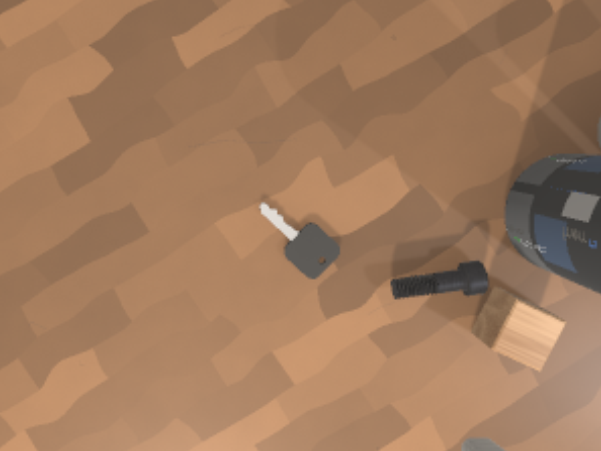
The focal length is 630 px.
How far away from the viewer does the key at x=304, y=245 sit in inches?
13.9
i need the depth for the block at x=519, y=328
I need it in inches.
13.6
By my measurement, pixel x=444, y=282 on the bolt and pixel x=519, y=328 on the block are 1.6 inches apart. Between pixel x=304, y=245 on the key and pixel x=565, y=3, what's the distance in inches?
7.1
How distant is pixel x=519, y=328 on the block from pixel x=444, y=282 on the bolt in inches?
1.6
